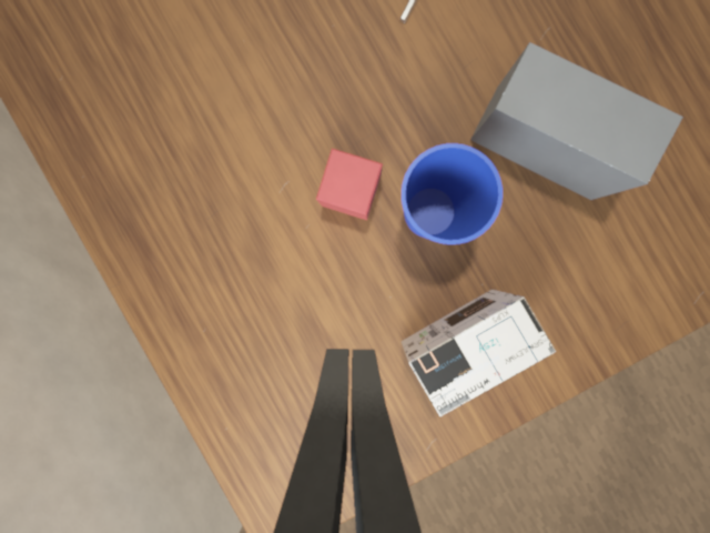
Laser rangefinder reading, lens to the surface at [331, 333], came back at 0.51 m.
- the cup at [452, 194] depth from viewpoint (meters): 0.484
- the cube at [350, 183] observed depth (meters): 0.447
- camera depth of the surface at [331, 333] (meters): 0.51
